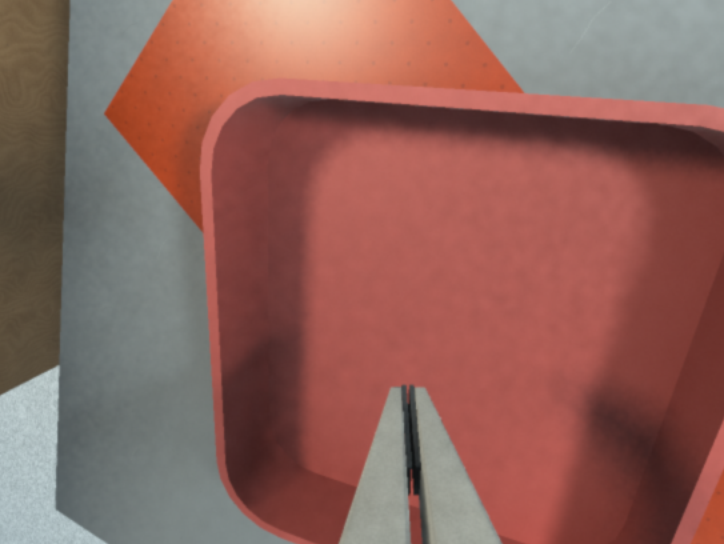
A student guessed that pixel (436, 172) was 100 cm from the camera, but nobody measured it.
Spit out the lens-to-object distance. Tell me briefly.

Close to 24.9 cm.

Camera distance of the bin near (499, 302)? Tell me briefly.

About 25.9 cm.

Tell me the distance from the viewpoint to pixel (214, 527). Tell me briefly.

Roughly 42.1 cm.

